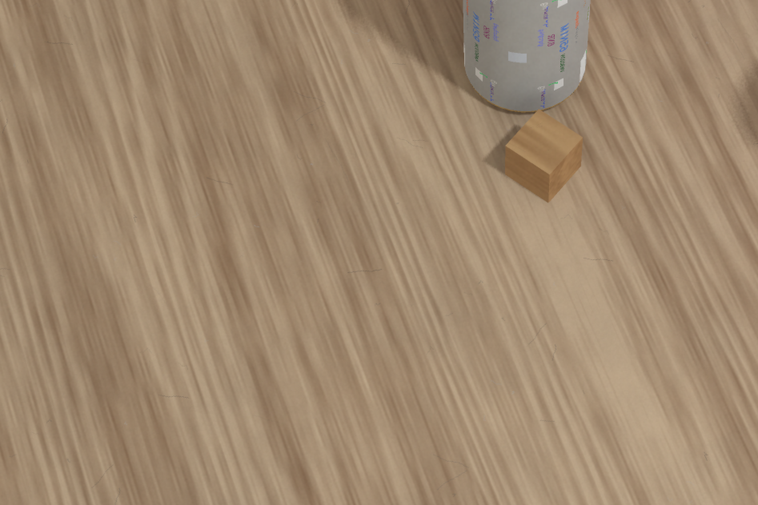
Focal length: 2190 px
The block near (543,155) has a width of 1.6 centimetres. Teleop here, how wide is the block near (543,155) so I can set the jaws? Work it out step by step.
Physical span ≈ 1.6 cm (as stated)
So the width is 1.6 cm.
